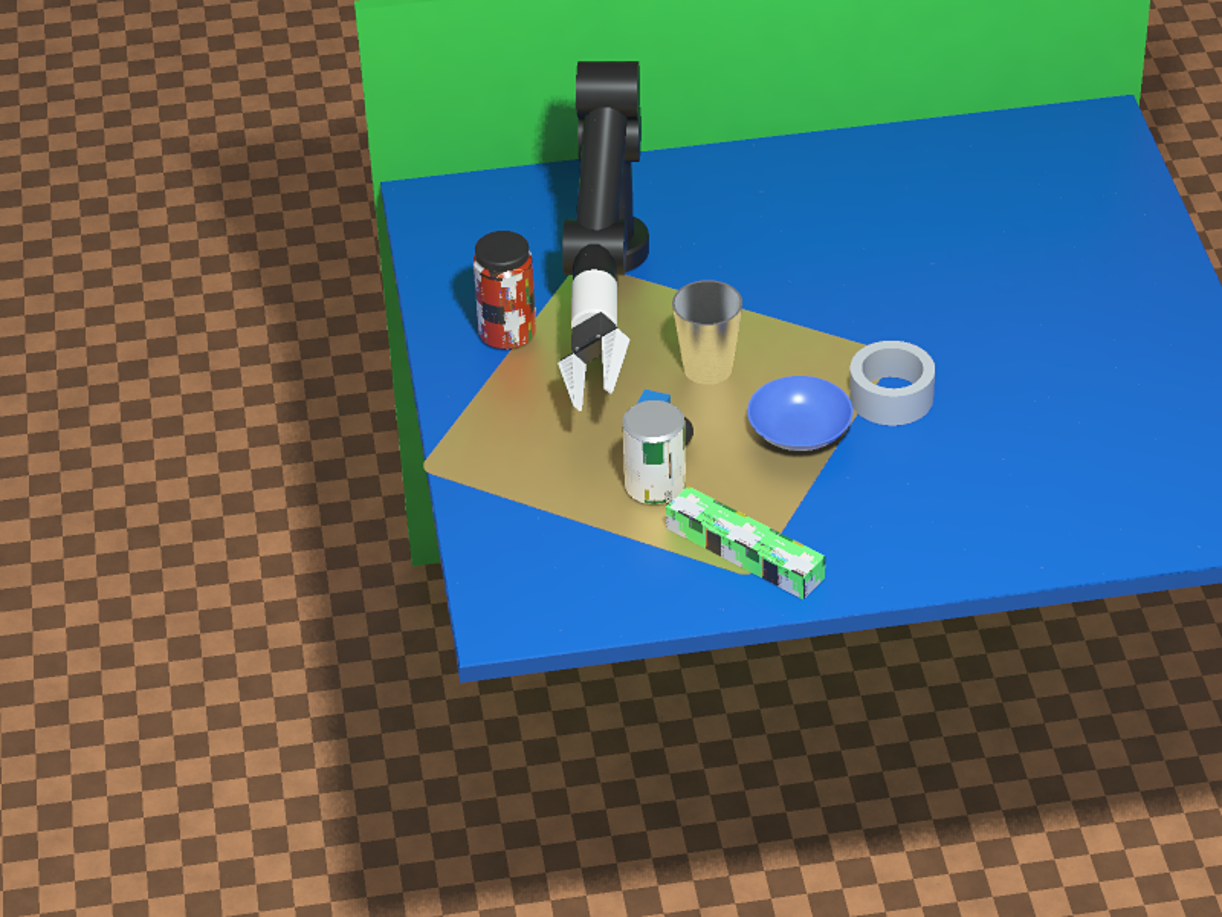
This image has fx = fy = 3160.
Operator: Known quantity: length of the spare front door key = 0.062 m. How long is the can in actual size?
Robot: Probably 0.12 m.
